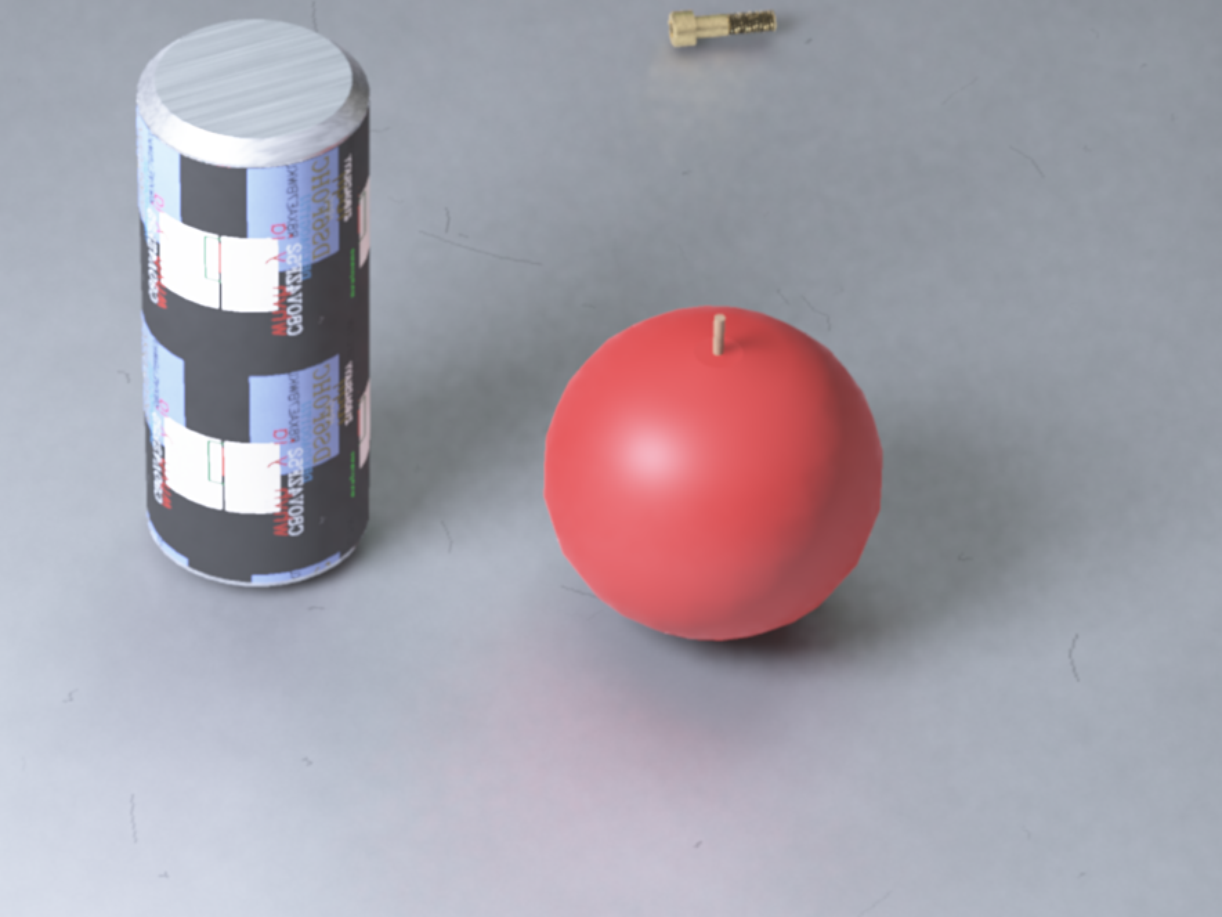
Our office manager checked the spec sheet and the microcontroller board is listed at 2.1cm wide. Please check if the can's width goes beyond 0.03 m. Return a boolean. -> true
